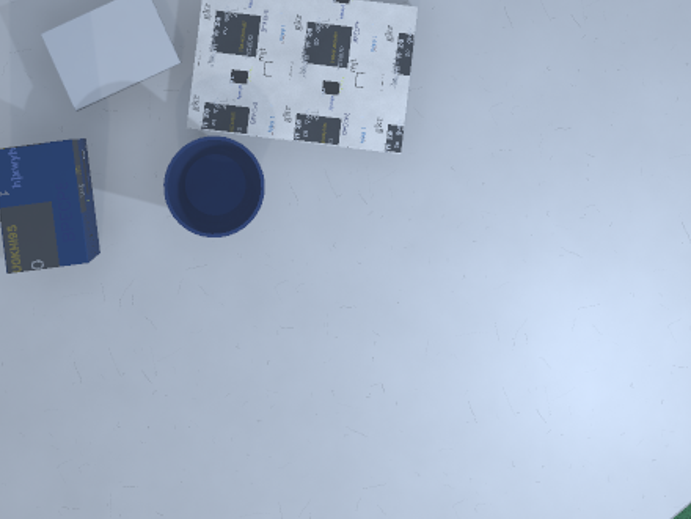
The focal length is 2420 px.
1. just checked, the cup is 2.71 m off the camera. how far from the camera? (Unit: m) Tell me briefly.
Along the camera's viewing axis, the cup is 2.71 m out.
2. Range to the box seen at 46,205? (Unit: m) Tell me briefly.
The distance between the lens and the box seen at 46,205 is 2.5 m.
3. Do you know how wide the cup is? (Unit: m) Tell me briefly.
The cup has a width of 0.11 m.
